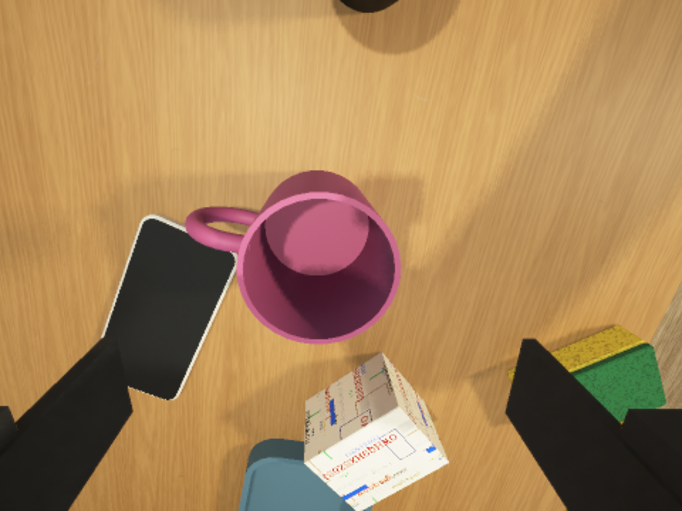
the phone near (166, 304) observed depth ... 260 mm
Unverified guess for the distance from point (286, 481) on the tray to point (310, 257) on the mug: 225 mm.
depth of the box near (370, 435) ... 245 mm
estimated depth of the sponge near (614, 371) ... 280 mm
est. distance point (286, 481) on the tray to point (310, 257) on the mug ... 232 mm
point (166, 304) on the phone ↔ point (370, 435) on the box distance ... 176 mm
